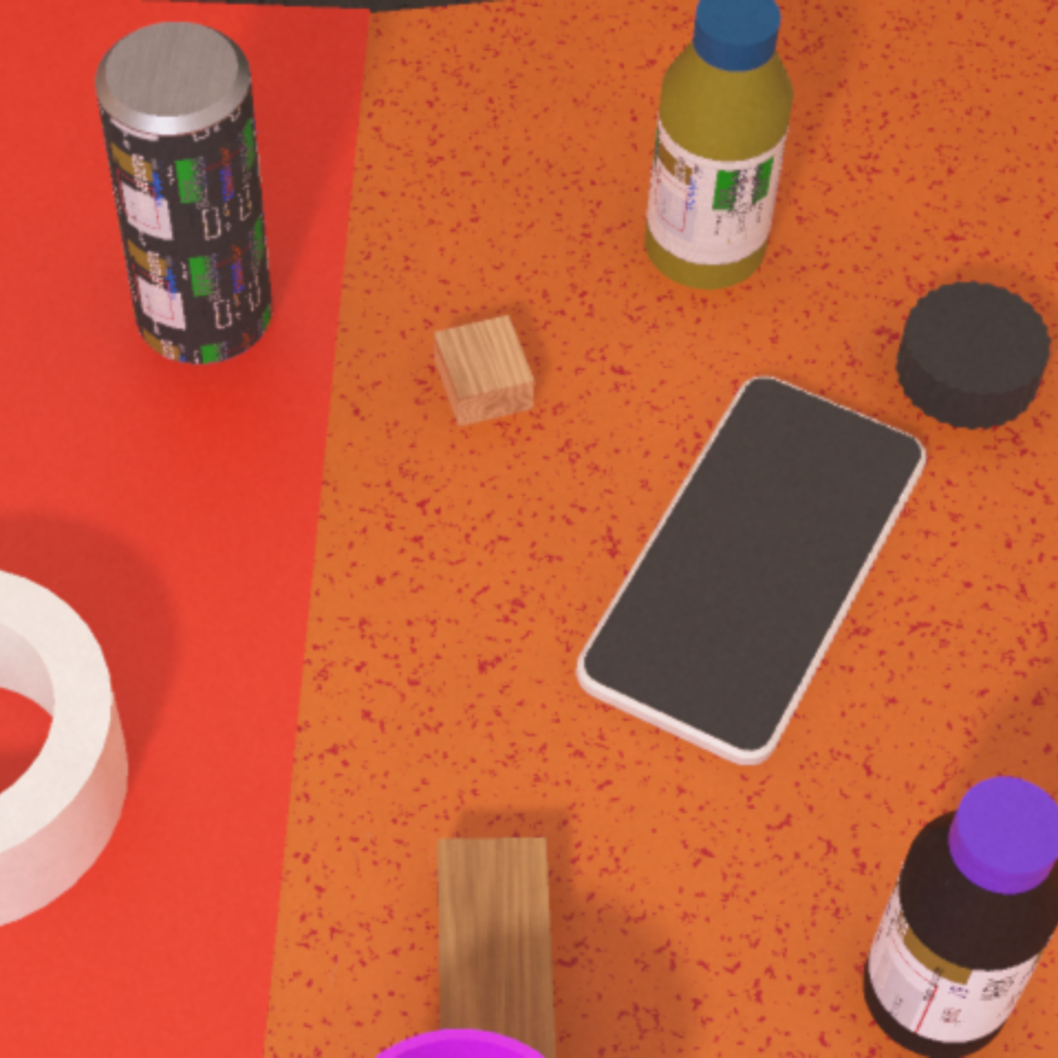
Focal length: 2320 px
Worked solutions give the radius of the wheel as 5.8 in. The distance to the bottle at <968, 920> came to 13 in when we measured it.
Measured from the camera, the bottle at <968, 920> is 13 in away.
